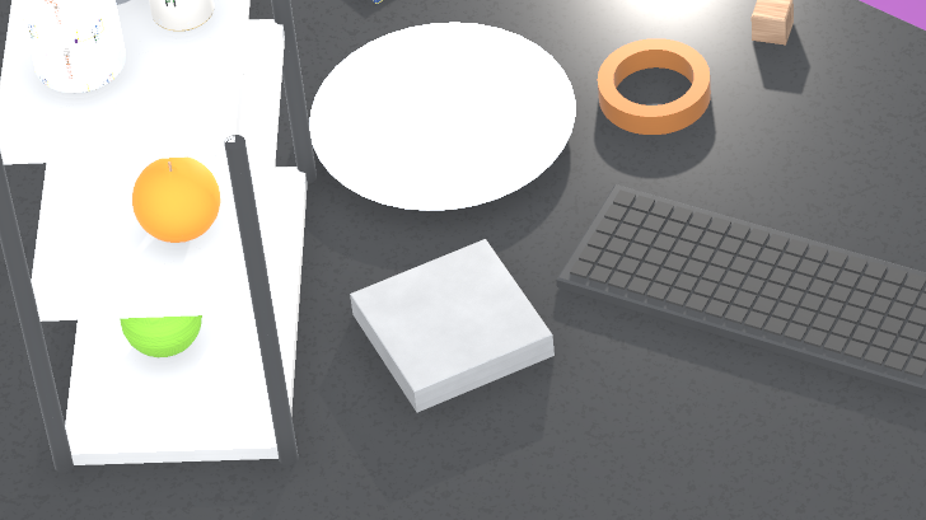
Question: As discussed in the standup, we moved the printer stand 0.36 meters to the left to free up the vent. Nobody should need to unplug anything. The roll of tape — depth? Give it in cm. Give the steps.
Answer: True span ≈ 10.5 cm
Edge pixels: (598, 86), (710, 86)
Span in the image = 710 - 598 = 112 px
Focal length ≈ 3920 px
Depth = focal length × true span / span in the image = 3920 × 10.5 / 112 = 367.5 cm
